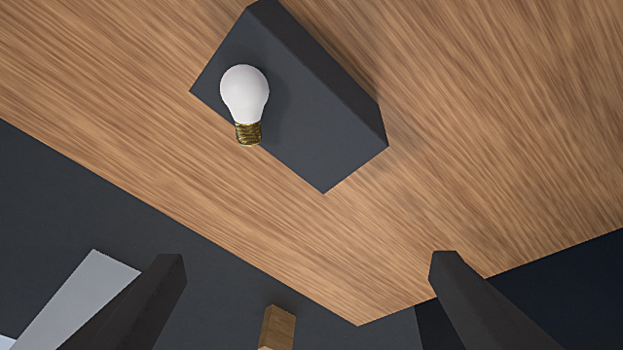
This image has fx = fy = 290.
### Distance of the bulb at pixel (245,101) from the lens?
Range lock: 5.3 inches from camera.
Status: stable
5.3 inches

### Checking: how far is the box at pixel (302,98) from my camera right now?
6.1 inches

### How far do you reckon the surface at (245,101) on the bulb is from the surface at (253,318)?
100.9 inches

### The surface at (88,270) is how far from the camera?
72.4 inches

